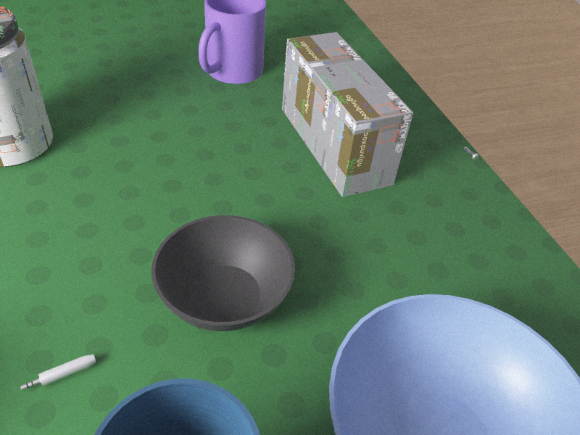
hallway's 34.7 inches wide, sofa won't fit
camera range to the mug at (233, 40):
26.8 inches.
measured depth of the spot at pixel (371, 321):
16.1 inches.
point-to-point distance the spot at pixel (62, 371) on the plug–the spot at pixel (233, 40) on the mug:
17.4 inches.
